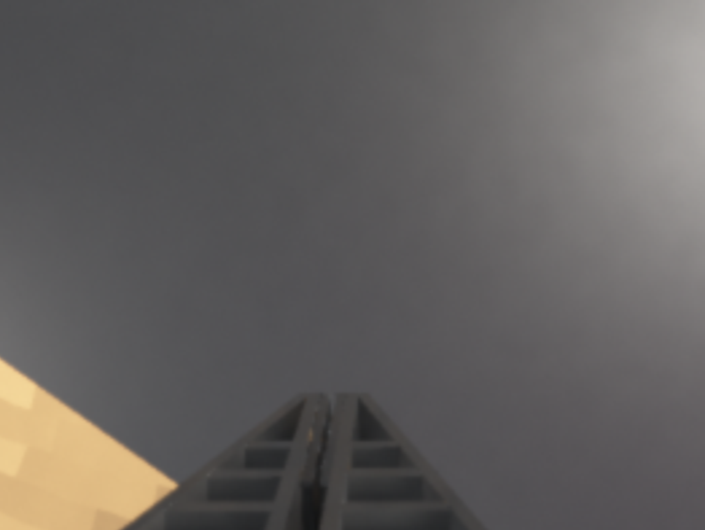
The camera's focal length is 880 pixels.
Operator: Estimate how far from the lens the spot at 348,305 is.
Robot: 0.298 metres
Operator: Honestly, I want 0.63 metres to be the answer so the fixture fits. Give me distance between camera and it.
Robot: 0.298 metres
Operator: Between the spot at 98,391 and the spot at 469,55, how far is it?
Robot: 0.169 metres
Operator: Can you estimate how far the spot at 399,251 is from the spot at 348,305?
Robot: 0.025 metres
